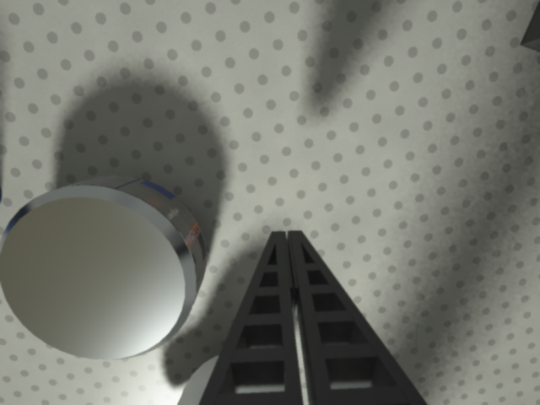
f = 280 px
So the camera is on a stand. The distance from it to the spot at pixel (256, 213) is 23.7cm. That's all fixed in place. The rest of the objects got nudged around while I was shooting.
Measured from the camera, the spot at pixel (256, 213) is 23.7cm away.
